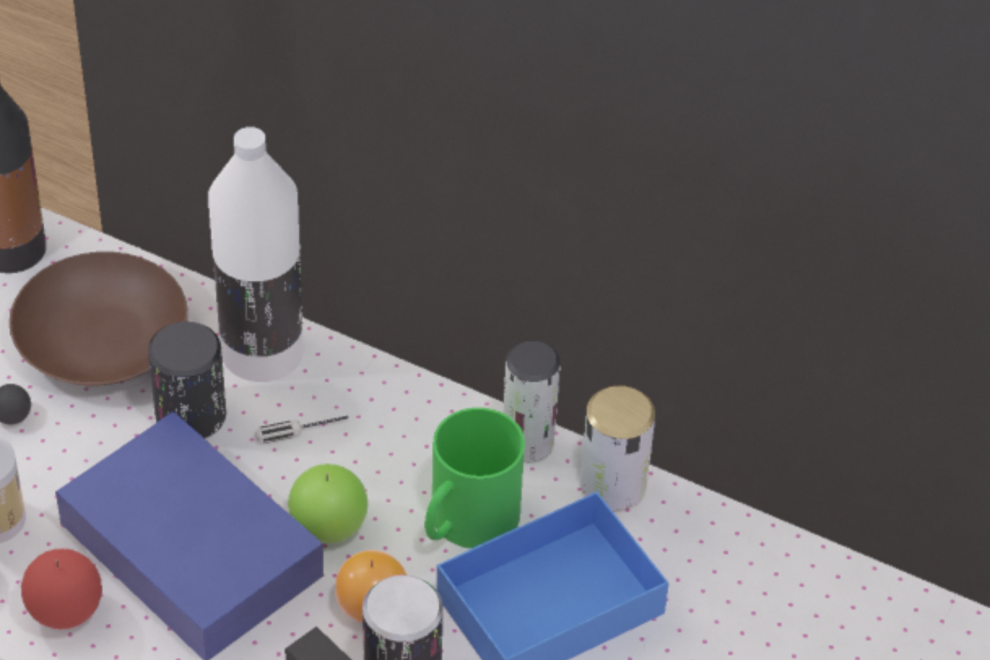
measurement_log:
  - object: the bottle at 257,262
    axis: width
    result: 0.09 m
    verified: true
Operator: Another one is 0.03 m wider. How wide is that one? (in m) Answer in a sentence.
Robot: That would be 0.12 m.
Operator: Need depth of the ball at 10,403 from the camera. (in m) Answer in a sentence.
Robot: Measured from the camera, the ball at 10,403 is 2.77 m away.
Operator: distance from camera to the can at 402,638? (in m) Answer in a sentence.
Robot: The distance between the lens and the can at 402,638 is 2.47 m.
